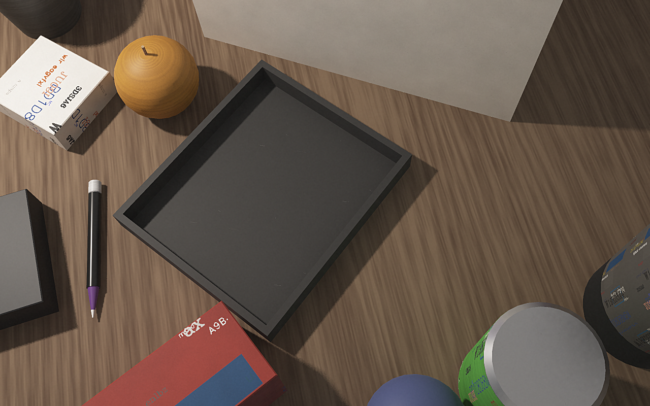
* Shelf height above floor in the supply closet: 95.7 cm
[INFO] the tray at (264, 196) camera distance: 55 cm
